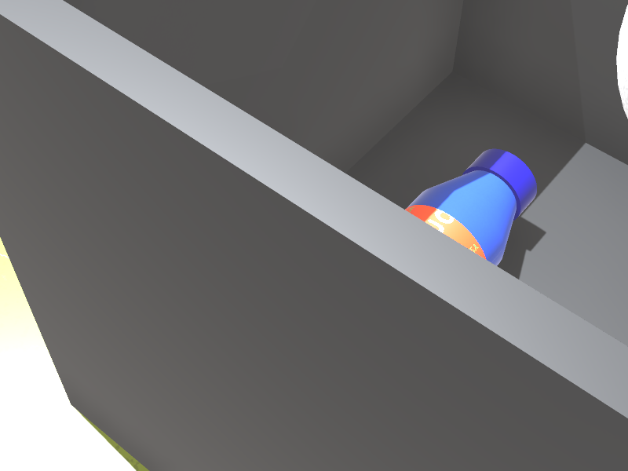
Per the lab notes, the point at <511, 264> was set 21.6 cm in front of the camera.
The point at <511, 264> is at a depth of 21.6 cm.
